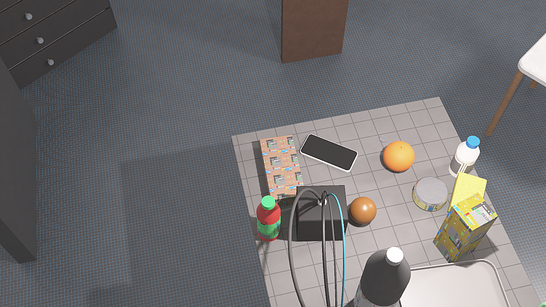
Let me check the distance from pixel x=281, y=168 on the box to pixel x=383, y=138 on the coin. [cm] roughly 30 cm
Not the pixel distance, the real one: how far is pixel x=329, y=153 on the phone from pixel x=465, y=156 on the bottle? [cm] roughly 34 cm
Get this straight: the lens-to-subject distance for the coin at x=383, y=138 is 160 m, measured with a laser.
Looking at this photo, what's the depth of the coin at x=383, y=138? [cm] That 160 m doesn't fit this picture. I'd estimate 156 cm.
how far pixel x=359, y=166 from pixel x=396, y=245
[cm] roughly 24 cm
